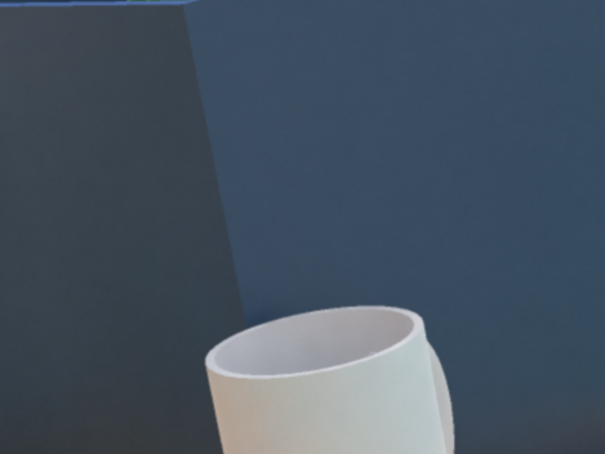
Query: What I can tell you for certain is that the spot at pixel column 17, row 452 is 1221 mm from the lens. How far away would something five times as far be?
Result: Going by the figure you gave, it's 6105 mm.
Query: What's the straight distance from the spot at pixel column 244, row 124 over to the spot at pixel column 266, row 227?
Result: Straight line: 48 mm.
